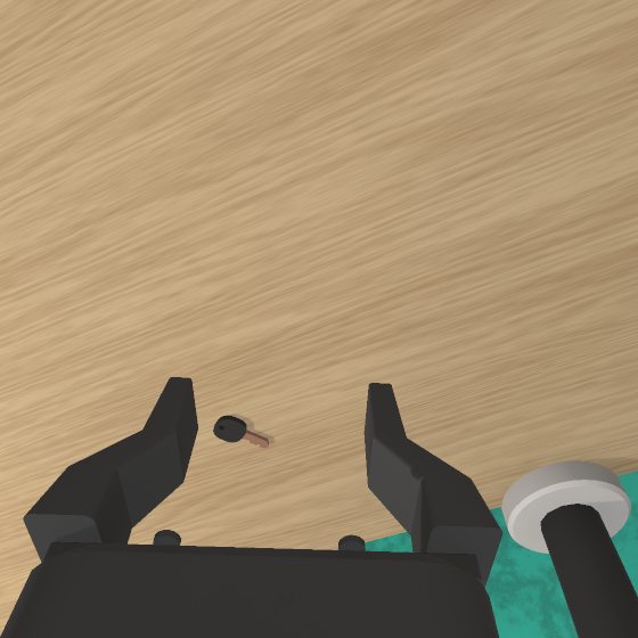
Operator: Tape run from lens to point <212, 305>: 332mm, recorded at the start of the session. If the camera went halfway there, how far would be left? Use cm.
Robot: 16.6
